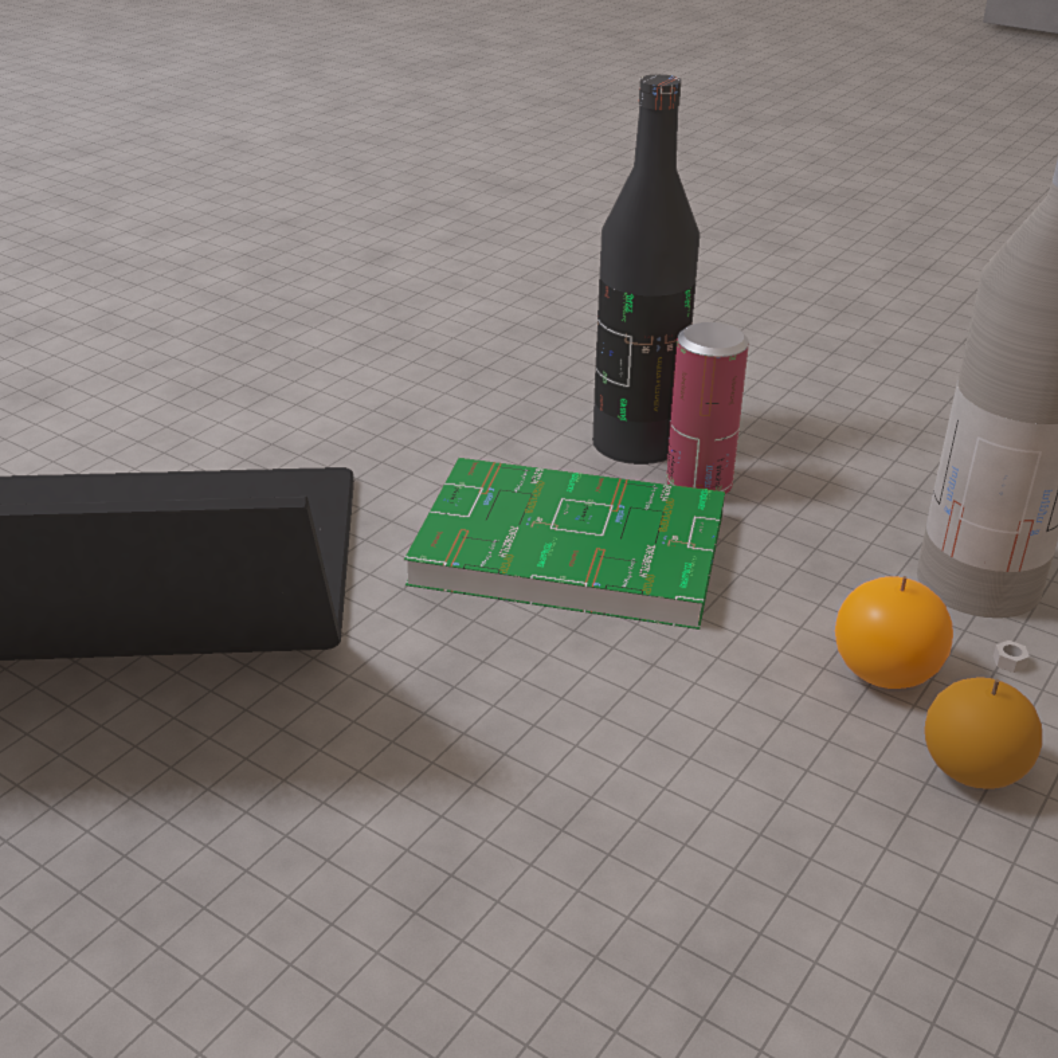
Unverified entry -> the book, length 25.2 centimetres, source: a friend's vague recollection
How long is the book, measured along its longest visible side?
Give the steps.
Depth ≈ 94.9 cm
Edges: (425, 518), (712, 561)
Size in pixels = √((712 − 425)² + (561 − 518)²) = 290 px
Focal length ≈ 1310 px
True size = depth × size in pixels / focal length = 94.9 × 290 / 1310 = 21.0 cm
